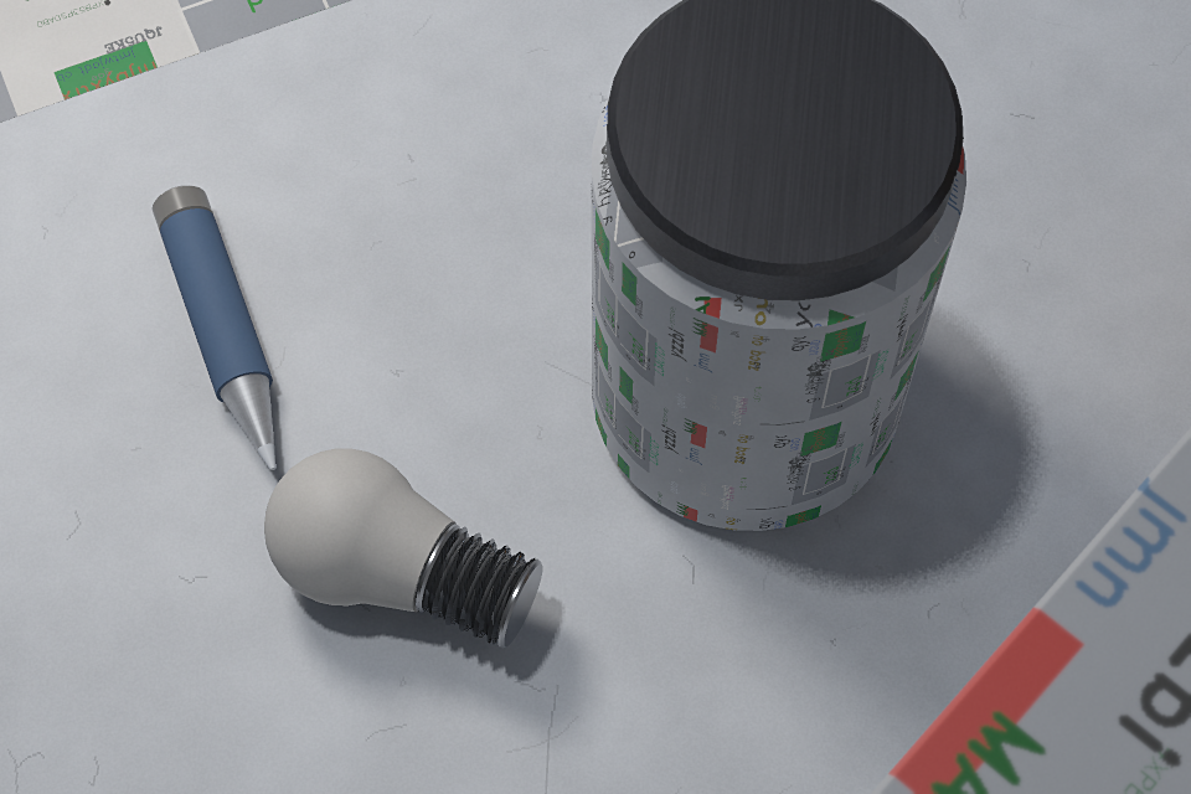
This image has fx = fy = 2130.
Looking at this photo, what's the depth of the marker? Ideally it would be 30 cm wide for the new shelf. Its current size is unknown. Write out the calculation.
Real size ≈ 1.6 cm
Edge pixels: (196, 338), (250, 319)
Size in pixels = √((250 − 196)² + (338 − 319)²) = 57 px
Distance = focal length × real size / size in pixels = 2130 × 1.6 / 57 = 59.8 cm
